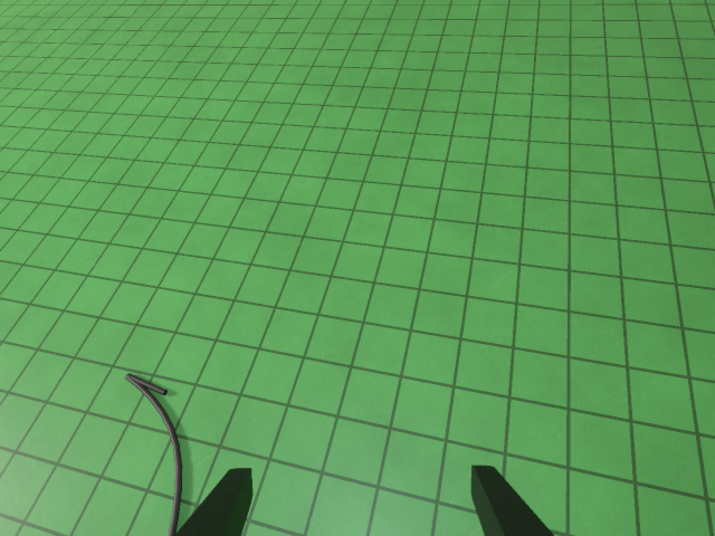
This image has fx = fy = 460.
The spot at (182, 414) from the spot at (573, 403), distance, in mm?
243 mm
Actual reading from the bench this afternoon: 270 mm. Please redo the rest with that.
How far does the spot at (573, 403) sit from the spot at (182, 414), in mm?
270 mm
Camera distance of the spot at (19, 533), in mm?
301 mm
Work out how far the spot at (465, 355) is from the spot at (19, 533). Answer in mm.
318 mm
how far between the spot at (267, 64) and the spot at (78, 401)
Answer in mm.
440 mm
